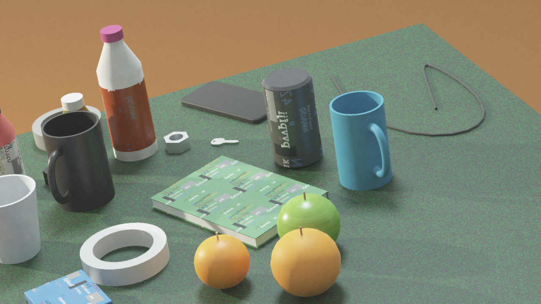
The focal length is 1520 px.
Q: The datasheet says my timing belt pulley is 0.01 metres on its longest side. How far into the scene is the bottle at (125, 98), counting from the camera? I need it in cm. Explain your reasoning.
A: Actual size: about 19.3 cm
Edge pixels: (110, 25), (138, 160)
Size in pixels = sqrt((138 - 110)^2 + (160 - 25)^2) = 138 px
Distance = focal length * actual size / size in pixels = 1520 * 19.3 / 138 = 212.6 cm
